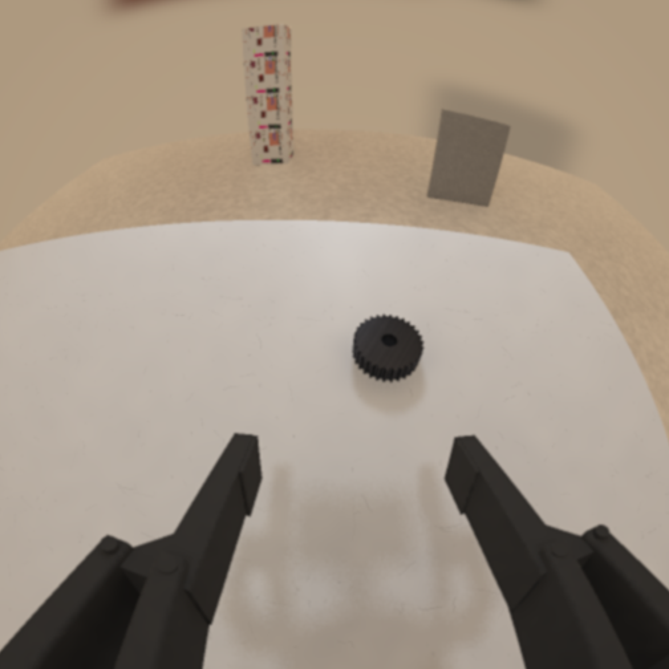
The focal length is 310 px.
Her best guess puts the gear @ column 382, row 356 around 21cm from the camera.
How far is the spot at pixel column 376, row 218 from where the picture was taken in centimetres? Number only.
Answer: 190
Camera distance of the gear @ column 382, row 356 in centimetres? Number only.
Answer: 19
